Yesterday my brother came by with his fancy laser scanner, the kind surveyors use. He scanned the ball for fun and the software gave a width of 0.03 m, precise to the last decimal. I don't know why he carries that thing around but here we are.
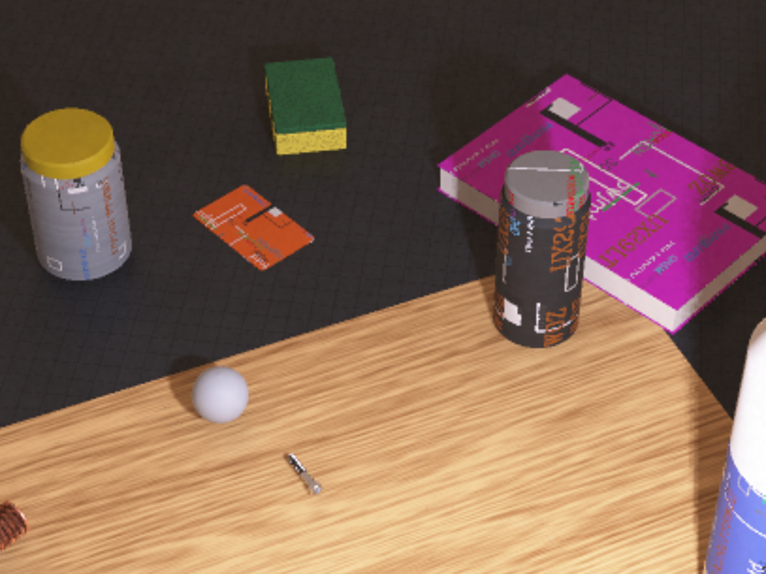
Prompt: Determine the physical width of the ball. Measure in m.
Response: The true width of the ball is 0.03 m.

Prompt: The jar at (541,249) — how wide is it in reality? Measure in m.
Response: The physical width of the jar at (541,249) comes out to 0.05 m.

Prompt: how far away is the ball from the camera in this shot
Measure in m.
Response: The distance from the camera to the ball is 1.01 m.

